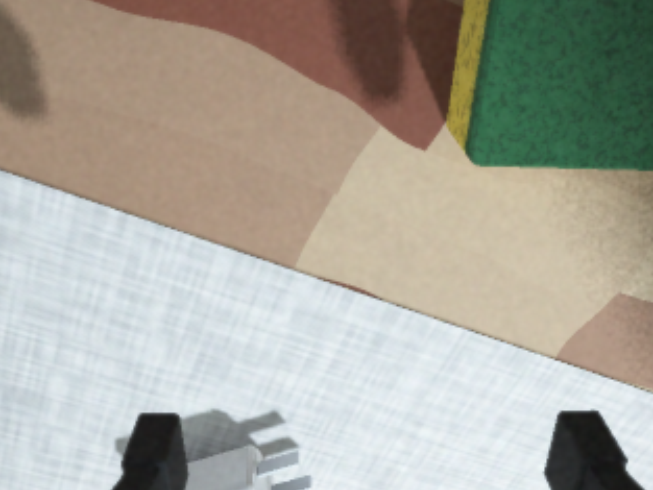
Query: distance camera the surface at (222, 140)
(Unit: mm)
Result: 175
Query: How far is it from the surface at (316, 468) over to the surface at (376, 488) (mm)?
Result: 26
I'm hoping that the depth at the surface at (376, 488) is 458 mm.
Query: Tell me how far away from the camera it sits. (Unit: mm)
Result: 237
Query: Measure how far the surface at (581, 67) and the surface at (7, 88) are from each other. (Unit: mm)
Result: 141
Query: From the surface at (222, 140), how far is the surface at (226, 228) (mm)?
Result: 26
